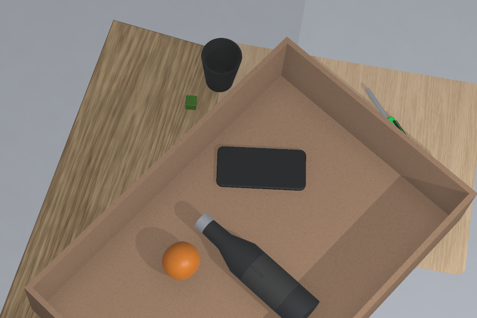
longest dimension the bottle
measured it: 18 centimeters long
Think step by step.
Physical size = 18.0 cm, as given
There's nothing to calculate: the length is 18.0 cm.
